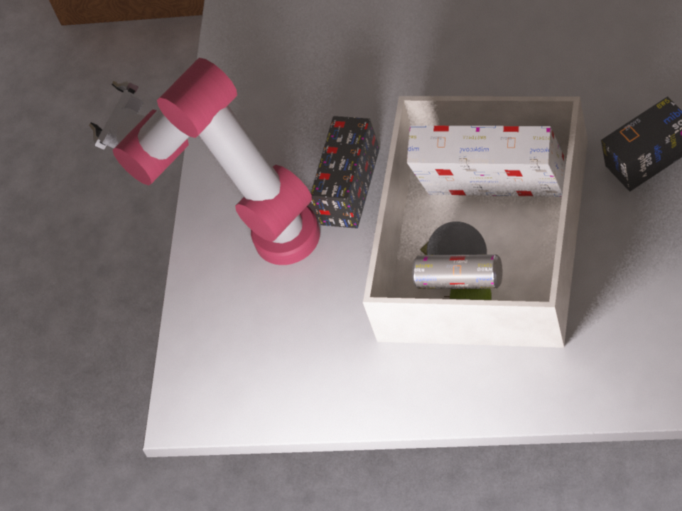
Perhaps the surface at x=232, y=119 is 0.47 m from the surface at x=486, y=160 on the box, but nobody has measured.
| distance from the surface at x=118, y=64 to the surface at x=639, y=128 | 1.95 m |
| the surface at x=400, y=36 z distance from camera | 3.73 m |
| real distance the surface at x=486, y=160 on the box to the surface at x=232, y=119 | 0.4 m |
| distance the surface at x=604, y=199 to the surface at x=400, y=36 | 0.52 m |
